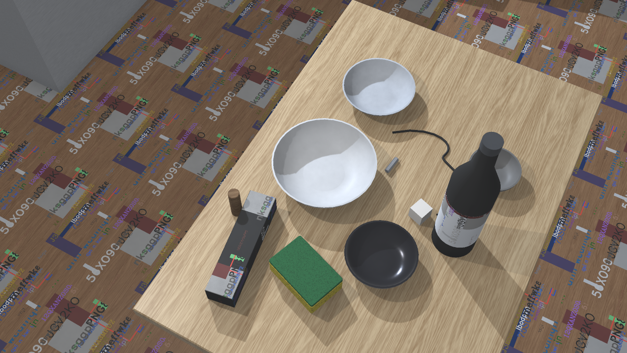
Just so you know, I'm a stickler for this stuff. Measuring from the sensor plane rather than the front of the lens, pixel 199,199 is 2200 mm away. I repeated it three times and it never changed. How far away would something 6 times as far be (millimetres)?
13200
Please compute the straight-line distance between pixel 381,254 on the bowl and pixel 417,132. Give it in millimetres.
278
